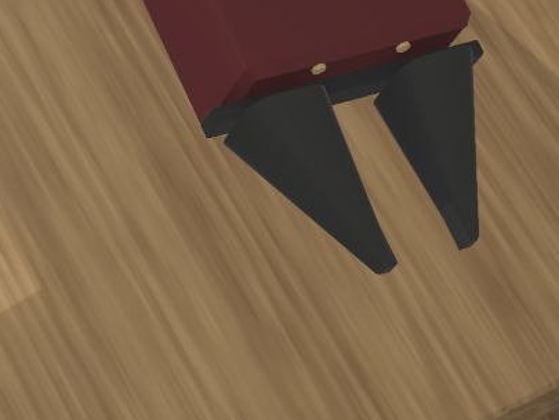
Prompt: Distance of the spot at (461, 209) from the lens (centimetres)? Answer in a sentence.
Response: The spot at (461, 209) sits 76.9 cm from the camera.

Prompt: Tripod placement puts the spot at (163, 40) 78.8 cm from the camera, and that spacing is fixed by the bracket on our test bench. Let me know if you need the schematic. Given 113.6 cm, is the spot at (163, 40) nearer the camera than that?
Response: yes

